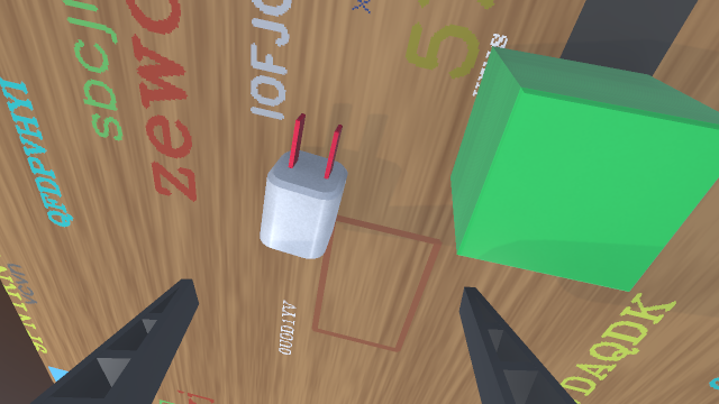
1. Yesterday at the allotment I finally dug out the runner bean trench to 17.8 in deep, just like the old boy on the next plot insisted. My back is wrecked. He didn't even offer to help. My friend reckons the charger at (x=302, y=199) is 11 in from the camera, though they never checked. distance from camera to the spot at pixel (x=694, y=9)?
4 in from the camera.
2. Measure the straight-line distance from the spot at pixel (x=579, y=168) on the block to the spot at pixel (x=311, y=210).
Just about 3 in.
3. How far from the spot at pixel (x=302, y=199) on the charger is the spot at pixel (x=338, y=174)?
I'd say 0.7 in.
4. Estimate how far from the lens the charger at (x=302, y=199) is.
4.8 in or so.
